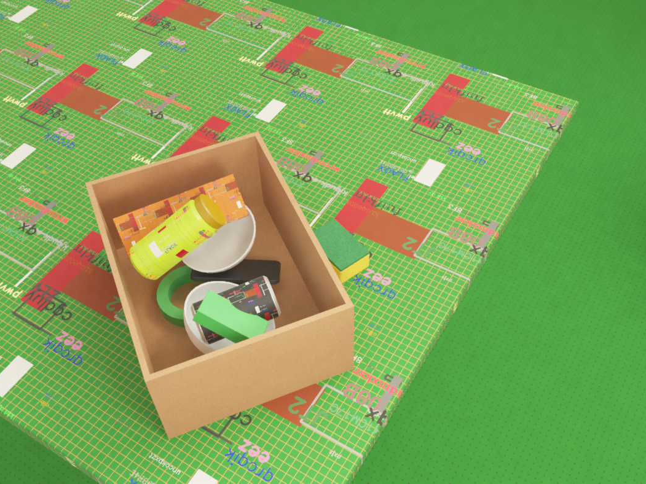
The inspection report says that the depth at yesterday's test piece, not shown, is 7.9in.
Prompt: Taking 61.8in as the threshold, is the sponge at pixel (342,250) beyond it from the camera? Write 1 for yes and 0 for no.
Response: 0

